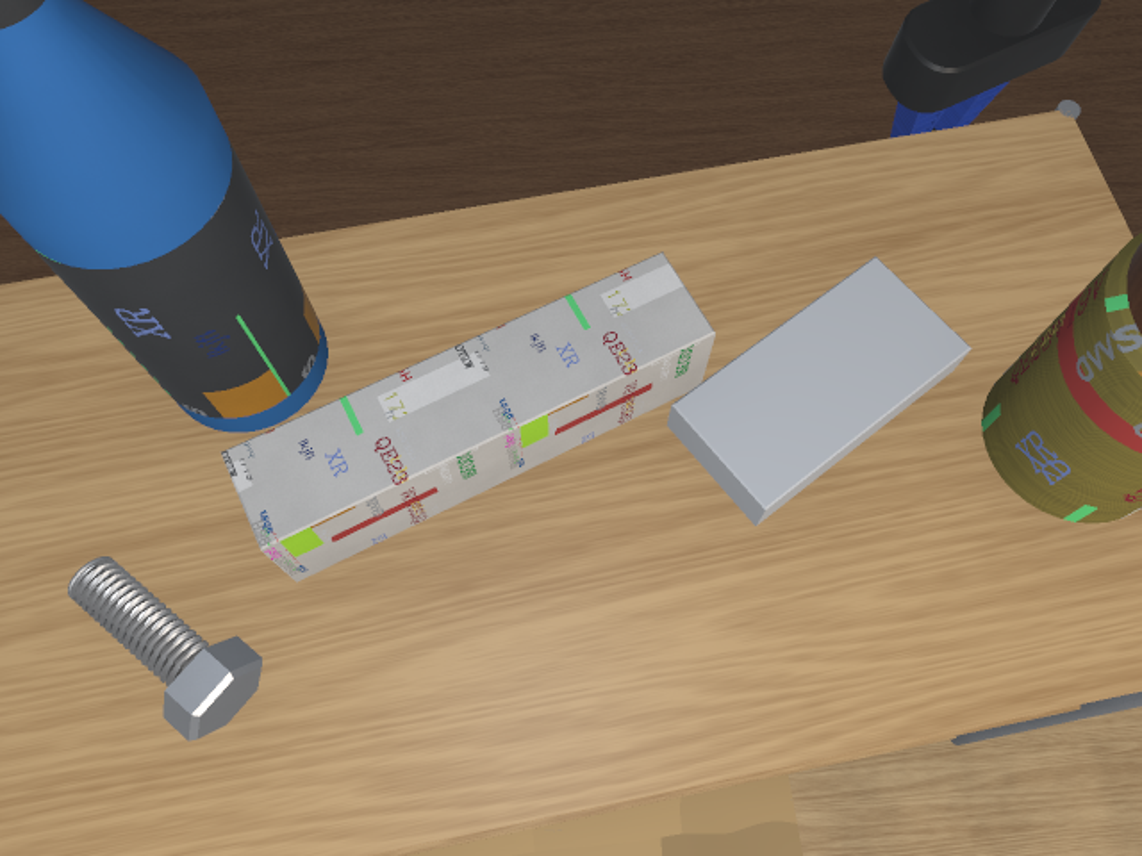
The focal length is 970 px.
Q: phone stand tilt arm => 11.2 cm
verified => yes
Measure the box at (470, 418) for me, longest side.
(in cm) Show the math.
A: Depth ≈ 34.6 cm
Edges: (249, 521), (701, 316)
Size in pixels = sqrt((701 - 249)^2 + (521 - 316)^2) = 496 px
Real size = depth * size in pixels / focal length = 34.6 * 496 / 970 = 17.7 cm
